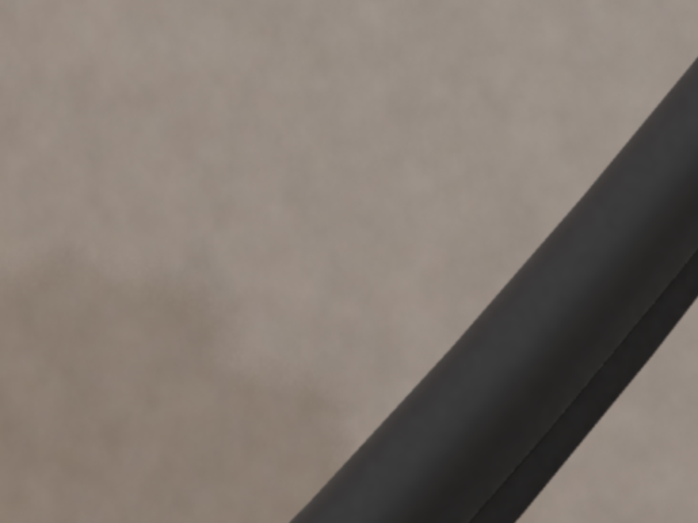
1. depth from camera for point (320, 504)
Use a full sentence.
Relative to the camera, point (320, 504) sits at a depth of 42 centimeters.
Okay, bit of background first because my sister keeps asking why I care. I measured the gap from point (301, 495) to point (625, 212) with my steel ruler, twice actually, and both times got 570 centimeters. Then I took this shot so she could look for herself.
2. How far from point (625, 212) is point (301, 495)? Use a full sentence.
The 3D distance between point (301, 495) and point (625, 212) comes to 570 centimeters.
